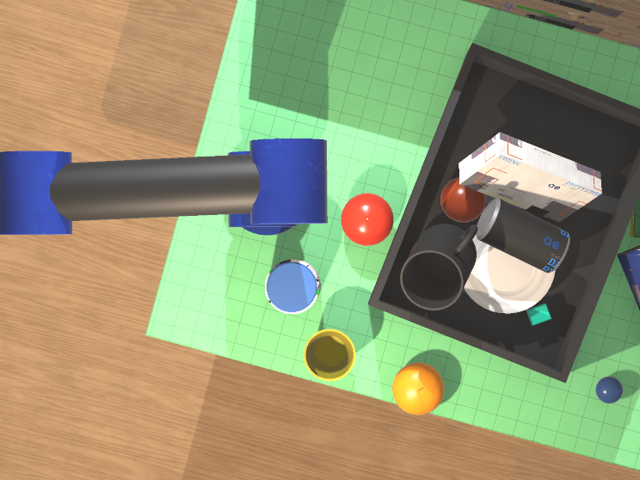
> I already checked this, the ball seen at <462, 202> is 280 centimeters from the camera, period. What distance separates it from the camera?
The ball seen at <462, 202> sits 280 centimeters from the camera.
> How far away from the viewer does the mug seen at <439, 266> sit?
Along the camera's viewing axis, the mug seen at <439, 266> is 279 centimeters out.
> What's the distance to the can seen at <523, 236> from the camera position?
The can seen at <523, 236> is at a depth of 274 centimeters.
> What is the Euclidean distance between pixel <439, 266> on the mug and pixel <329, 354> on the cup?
The segment joining pixel <439, 266> on the mug and pixel <329, 354> on the cup has a length of 22 centimeters.
